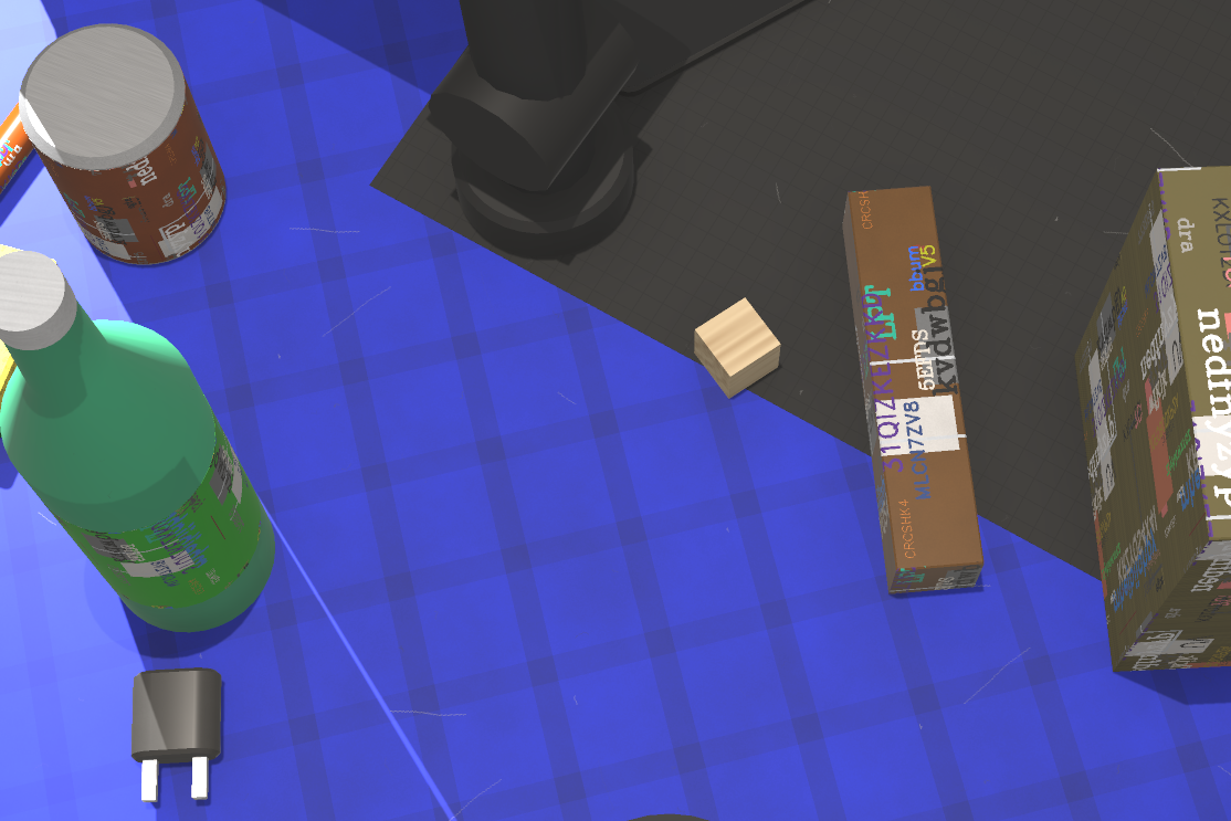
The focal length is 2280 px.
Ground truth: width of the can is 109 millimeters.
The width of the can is 109 millimeters.
